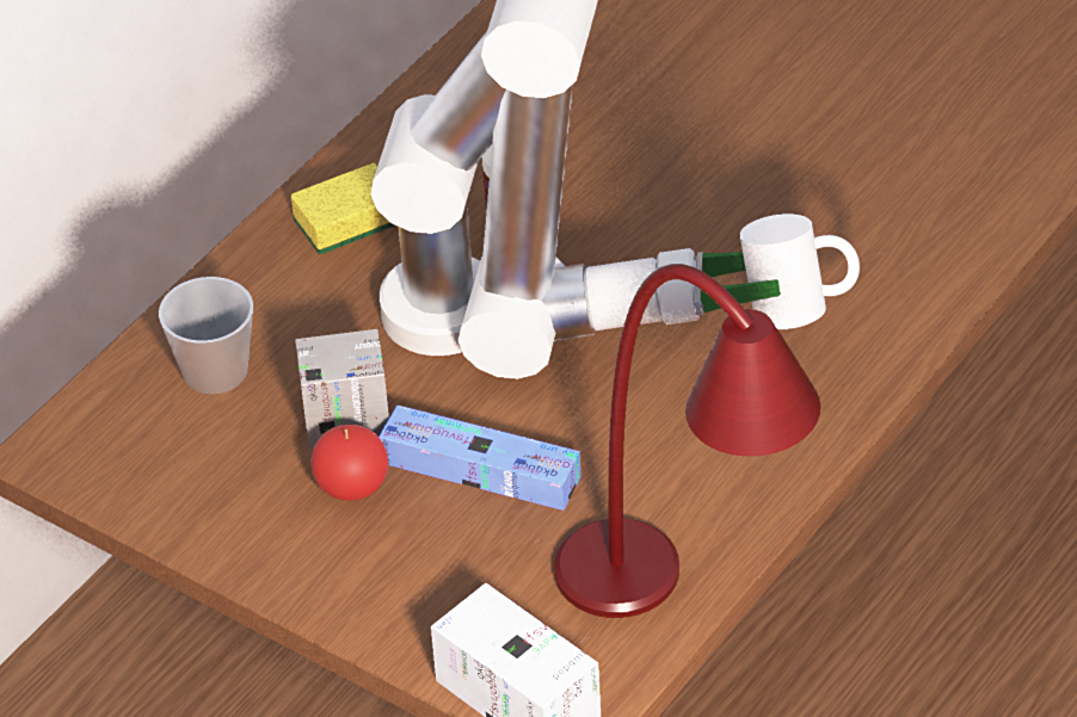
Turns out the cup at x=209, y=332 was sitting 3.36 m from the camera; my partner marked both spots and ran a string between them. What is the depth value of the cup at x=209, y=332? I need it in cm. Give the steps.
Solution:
Depth = 336.0 cm (your figure)
Answer: 336.0 cm
